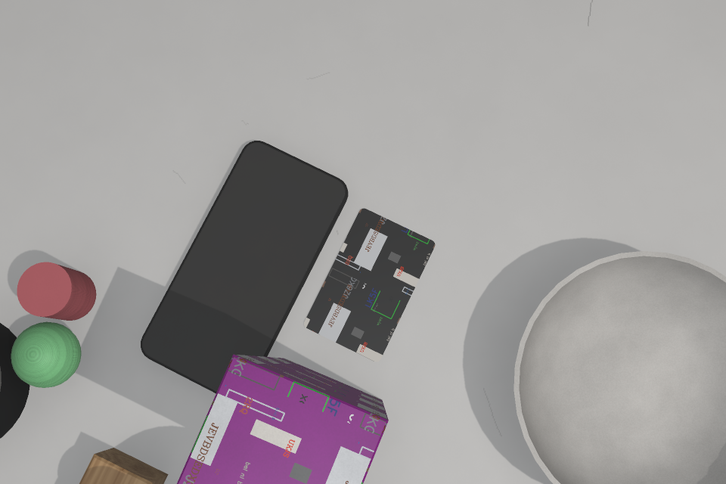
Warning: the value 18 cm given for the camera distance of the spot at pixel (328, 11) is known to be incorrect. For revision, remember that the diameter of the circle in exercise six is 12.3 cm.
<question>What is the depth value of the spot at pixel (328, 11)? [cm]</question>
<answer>approximately 53.6 cm</answer>
